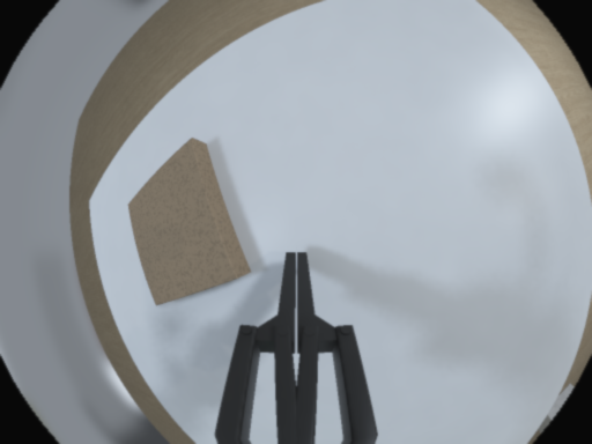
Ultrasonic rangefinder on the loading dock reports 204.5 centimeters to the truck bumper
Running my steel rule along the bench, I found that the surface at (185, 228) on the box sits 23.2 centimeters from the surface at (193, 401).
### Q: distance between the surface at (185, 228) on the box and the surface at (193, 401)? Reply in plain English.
The stated value is 23.2 centimeters.

